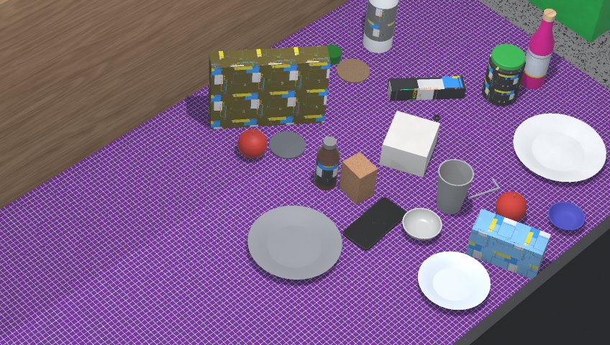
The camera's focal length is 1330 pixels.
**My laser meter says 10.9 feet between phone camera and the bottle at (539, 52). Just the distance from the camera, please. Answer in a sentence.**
The camera is 10.9 feet from the bottle at (539, 52).

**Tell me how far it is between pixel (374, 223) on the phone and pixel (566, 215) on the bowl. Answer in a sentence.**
I get 1.5 feet.

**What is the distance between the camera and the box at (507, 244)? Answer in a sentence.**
The depth is 9.7 feet.

